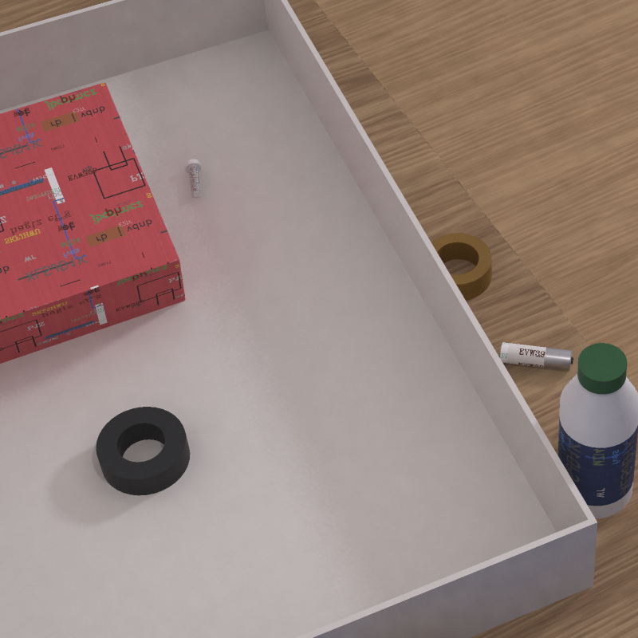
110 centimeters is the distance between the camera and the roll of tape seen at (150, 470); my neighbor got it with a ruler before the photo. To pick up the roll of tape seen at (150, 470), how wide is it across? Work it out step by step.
Depth = 110.0 cm (from the question)
Opposite edges: (101, 465), (185, 437)
Apparent size = √((185 − 101)² + (465 − 437)²) = 89 px
Focal length ≈ 1710 px
Actual size = depth × apparent size / focal length = 110.0 × 89 / 1710 = 5.7 cm
